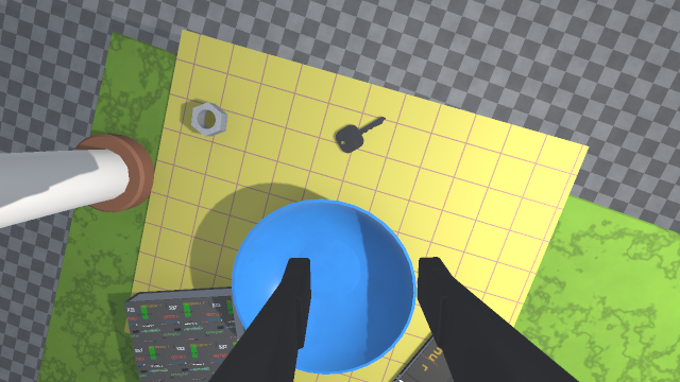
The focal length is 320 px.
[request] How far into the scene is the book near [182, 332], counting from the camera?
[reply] ~0.382 m
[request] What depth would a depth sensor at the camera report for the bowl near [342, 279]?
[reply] ~0.382 m
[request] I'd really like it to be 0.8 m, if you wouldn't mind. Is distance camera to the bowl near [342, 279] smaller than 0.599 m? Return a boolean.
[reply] true
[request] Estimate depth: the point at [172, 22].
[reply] ~0.956 m
